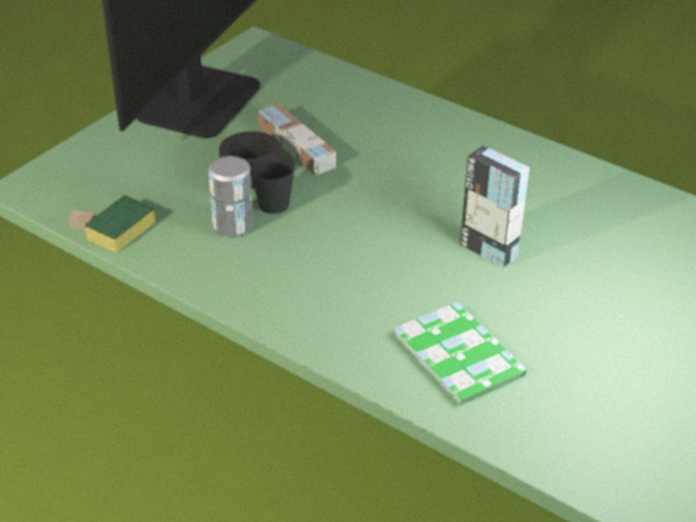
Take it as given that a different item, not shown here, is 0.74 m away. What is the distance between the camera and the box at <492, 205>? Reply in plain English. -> The camera is separated from the box at <492, 205> by 1.88 m.
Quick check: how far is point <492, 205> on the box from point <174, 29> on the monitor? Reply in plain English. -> Measured point to point, point <492, 205> on the box and point <174, 29> on the monitor are 0.67 m apart.
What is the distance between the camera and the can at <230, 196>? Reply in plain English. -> The camera sees the can at <230, 196> at a depth of 1.93 m.
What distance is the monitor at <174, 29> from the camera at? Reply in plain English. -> The range from the camera to the monitor at <174, 29> is 2.13 m.
